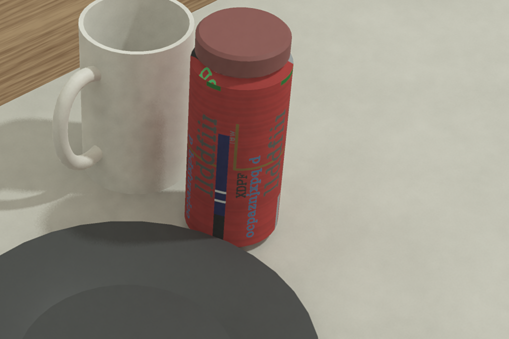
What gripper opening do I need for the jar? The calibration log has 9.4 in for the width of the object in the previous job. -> Approximately 2.3 in.
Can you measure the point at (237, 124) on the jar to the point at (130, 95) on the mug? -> Approximately 3.5 in.
